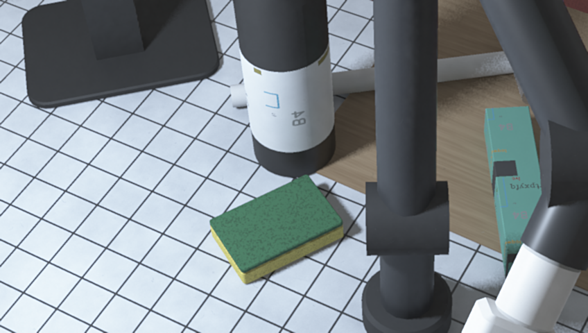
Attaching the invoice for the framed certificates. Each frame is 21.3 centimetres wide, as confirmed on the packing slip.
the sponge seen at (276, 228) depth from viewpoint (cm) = 122.8
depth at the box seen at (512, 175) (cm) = 123.3
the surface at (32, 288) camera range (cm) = 123.2
